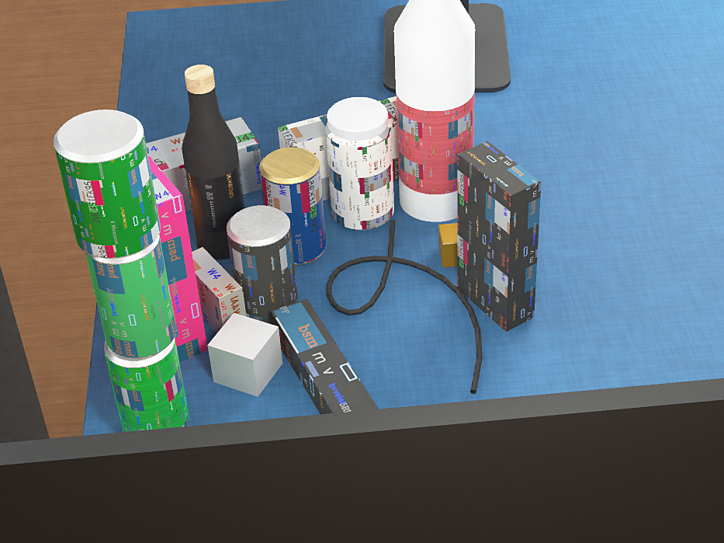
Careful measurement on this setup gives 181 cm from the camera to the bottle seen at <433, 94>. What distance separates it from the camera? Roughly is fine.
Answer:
181 cm
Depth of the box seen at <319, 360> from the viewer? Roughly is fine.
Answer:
168 cm
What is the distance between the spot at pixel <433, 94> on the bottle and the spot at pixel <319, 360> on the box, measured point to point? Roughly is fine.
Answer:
40 cm
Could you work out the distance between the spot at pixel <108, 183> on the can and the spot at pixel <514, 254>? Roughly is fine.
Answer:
55 cm
